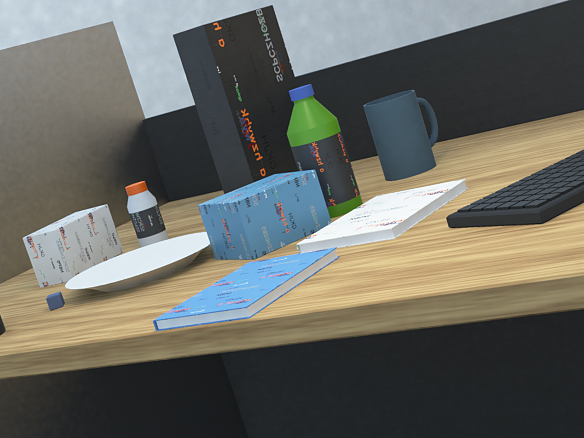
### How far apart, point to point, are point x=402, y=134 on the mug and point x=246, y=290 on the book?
Roughly 0.503 meters

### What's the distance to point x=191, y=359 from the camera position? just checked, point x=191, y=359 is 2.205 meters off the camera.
2.205 meters

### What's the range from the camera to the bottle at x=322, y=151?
Roughly 1.499 meters

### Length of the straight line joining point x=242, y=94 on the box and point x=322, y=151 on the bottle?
Roughly 0.246 meters

